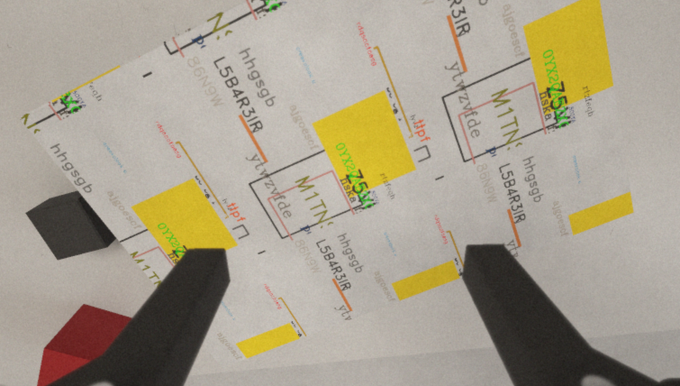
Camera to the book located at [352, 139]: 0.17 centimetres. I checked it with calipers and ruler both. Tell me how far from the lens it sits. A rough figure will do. I think there's been a mix-up: it looks like 18 centimetres, not 0.17 centimetres.
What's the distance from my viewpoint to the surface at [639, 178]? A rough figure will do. 22 centimetres
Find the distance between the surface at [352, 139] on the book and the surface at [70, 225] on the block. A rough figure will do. 16 centimetres
